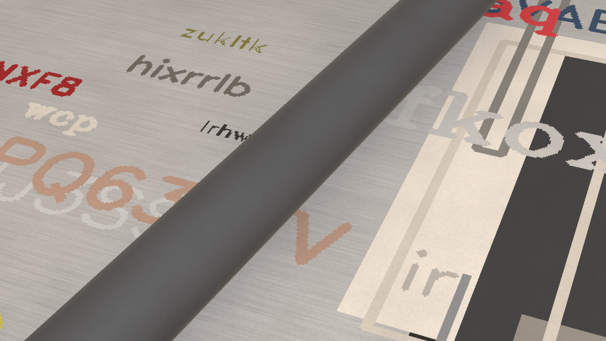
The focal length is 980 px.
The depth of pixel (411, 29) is 31.9 centimeters.
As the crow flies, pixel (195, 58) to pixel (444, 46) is 8.9 centimeters.
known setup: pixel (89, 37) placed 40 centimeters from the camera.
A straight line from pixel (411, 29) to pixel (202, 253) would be 12.7 centimeters long.
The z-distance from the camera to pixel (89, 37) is 40 centimeters.
